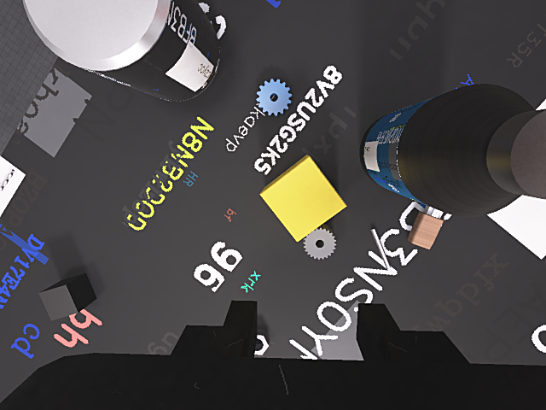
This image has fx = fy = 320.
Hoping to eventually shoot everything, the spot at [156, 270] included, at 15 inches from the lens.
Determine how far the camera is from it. 11.3 inches
